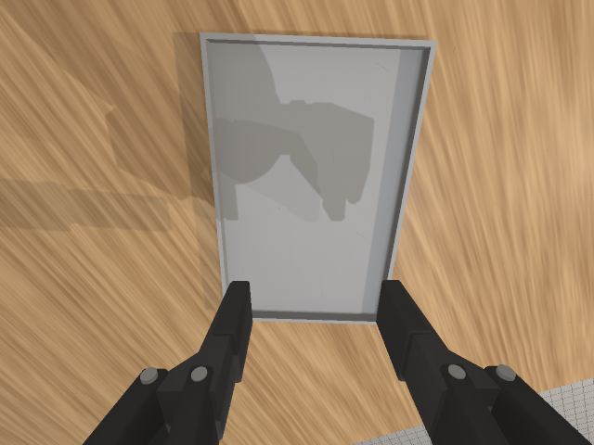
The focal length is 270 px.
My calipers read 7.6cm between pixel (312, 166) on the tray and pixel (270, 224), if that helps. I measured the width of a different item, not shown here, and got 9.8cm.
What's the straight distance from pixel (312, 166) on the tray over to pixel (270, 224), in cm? 7.6cm
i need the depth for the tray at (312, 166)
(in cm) 26.1cm
